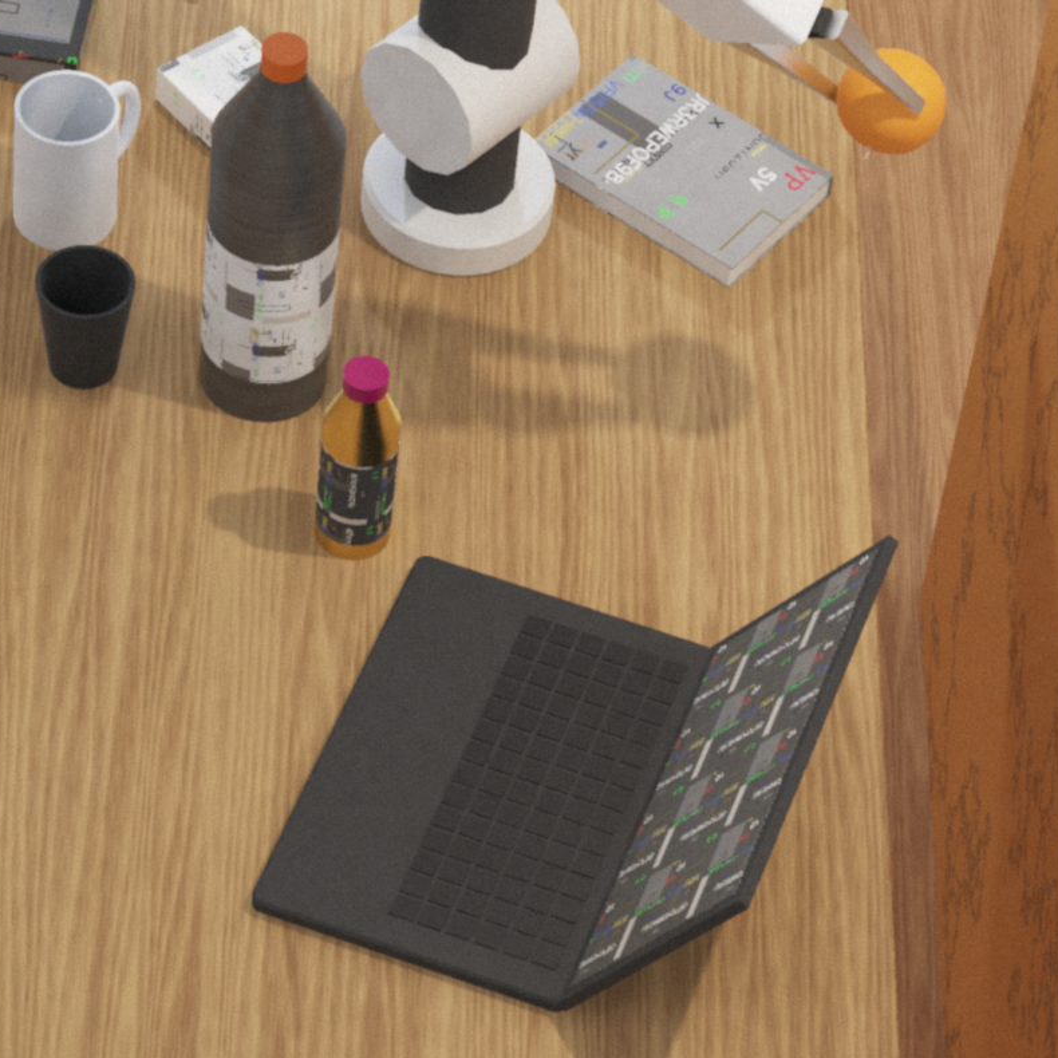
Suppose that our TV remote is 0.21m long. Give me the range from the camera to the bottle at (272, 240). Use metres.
3.43m.
